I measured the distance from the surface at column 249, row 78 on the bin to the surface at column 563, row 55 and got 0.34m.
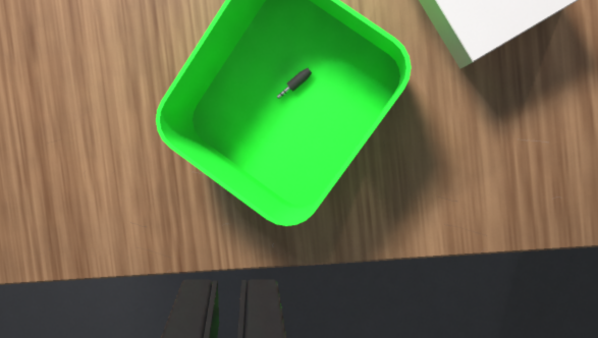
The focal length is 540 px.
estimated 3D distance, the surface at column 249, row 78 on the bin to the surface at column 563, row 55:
0.34m
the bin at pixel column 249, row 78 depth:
0.62m
